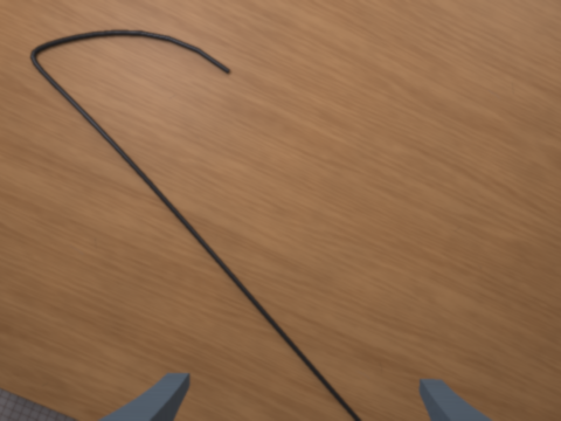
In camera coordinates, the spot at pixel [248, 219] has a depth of 42.5 cm.
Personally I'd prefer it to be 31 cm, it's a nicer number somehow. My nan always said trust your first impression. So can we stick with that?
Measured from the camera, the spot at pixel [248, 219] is 42.5 cm away.
